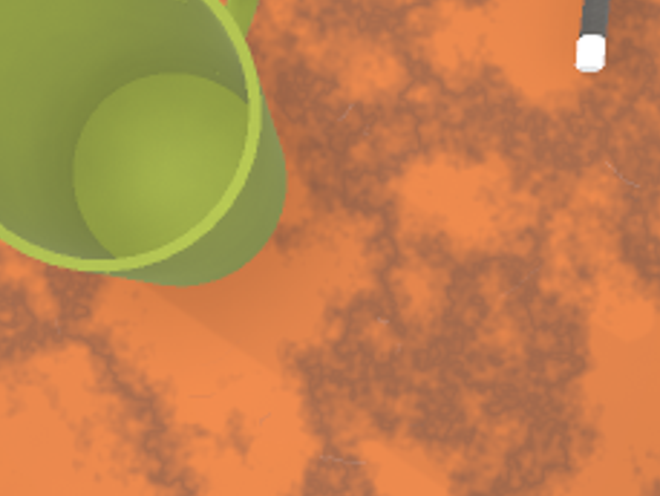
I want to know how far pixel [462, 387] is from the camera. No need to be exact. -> around 32 centimeters
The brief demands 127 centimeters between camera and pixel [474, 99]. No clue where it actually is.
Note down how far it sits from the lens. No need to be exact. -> around 33 centimeters
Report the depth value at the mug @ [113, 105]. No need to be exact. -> around 32 centimeters
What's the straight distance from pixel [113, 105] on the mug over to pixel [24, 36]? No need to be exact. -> around 7 centimeters
